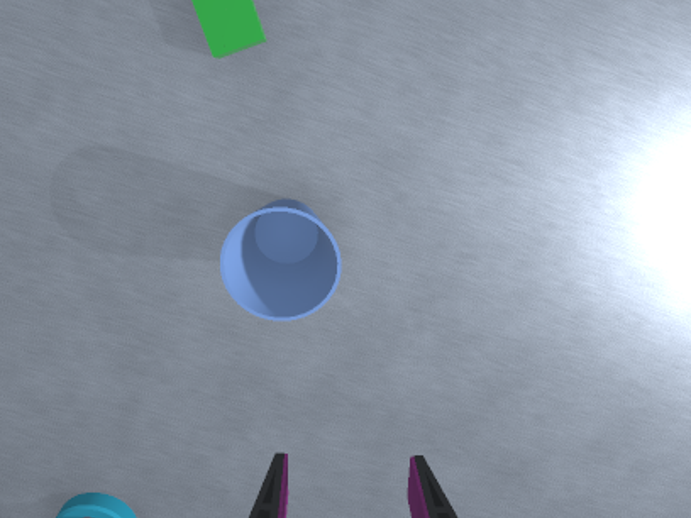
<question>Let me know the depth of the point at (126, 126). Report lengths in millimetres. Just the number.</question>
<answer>400</answer>
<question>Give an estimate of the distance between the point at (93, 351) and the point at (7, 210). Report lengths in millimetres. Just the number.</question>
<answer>155</answer>
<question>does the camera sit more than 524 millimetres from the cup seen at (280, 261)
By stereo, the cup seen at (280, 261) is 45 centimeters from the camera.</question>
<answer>No.</answer>
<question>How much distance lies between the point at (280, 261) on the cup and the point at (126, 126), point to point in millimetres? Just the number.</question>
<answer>179</answer>
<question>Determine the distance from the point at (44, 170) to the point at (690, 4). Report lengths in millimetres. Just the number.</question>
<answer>558</answer>
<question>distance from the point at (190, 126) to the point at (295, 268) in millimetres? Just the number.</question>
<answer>155</answer>
